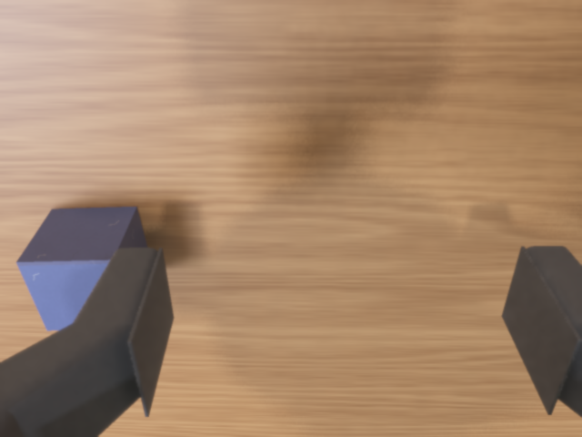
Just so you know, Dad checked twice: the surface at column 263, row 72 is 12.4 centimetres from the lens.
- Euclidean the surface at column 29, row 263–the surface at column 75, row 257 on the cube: 1.1 centimetres
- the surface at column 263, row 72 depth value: 12.4 centimetres
